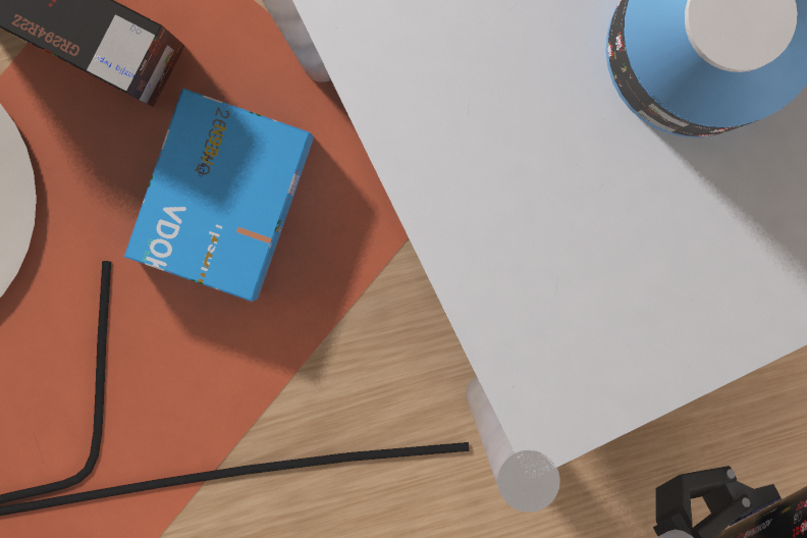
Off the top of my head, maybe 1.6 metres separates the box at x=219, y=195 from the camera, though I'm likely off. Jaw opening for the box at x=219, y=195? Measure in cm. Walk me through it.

Distance ≈ 176.7 cm
Opposite edges: (153, 172), (284, 218)
Size in pixels = sqrt((284 - 153)^2 + (218 - 172)^2) = 139 px
Focal length ≈ 3610 px
Physical size = distance * size in pixels / focal length = 176.7 * 139 / 3610 = 6.8 cm
